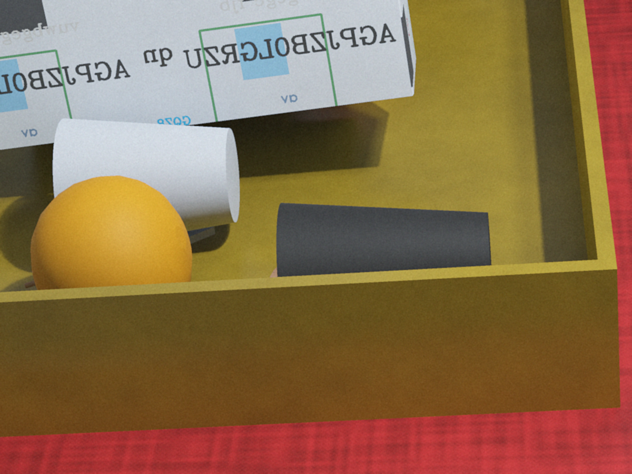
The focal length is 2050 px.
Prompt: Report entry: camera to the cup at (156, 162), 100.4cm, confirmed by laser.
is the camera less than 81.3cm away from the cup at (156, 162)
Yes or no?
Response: No

